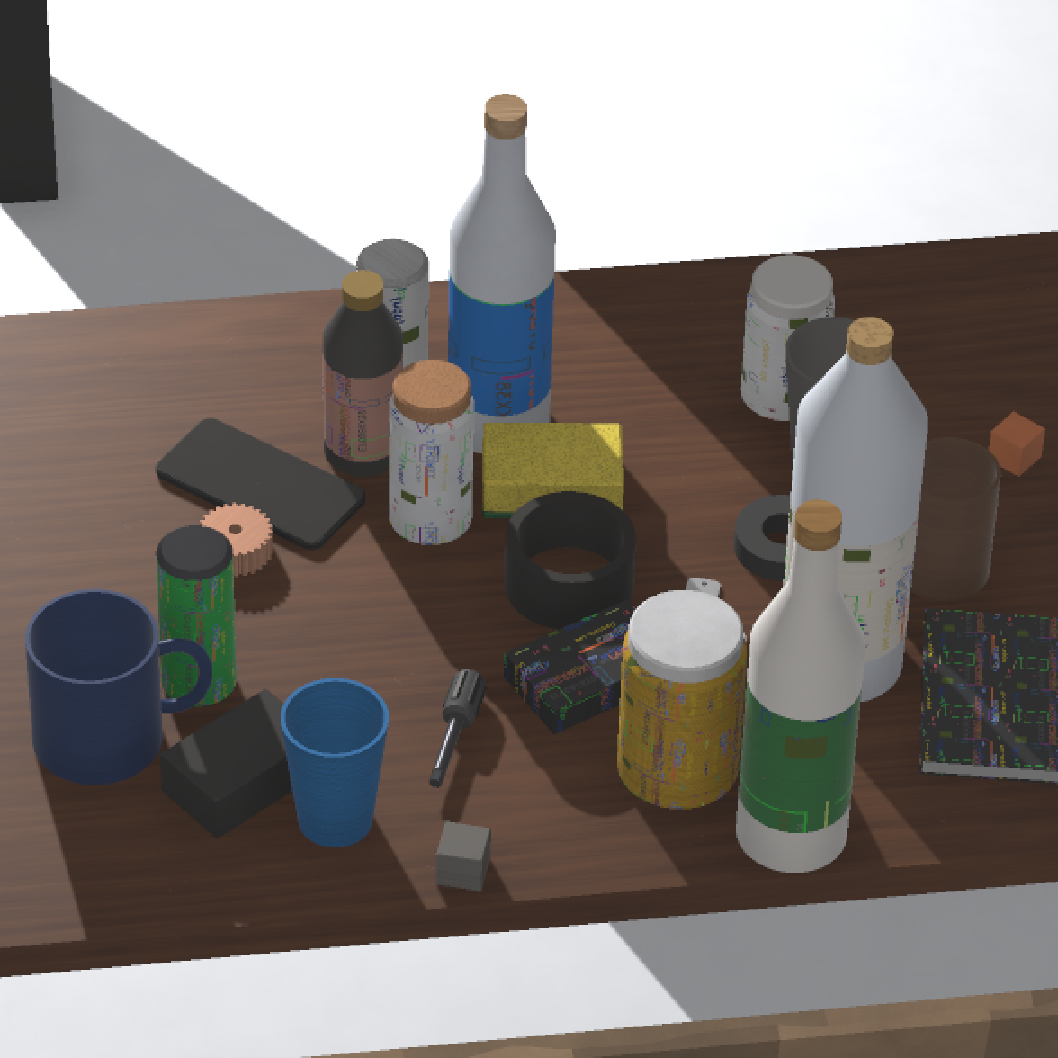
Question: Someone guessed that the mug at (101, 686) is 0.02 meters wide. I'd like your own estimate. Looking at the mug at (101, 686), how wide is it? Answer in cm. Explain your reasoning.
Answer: Depth ≈ 344.0 cm
Edges: (28, 630), (161, 737)
Size in pixels = √((161 - 28)² + (737 - 630)²) = 171 px
Focal length ≈ 4990 px
True size = depth · size in pixels / focal length = 344.0 · 171 / 4990 = 11.8 cm
